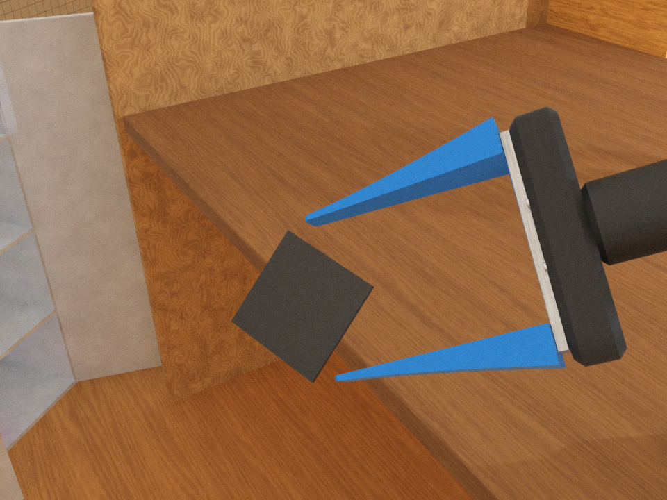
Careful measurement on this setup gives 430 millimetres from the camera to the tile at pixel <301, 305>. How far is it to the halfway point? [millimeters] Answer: 215 millimetres.
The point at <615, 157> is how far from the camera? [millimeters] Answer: 1086 millimetres.
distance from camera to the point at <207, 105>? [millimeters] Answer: 1313 millimetres.
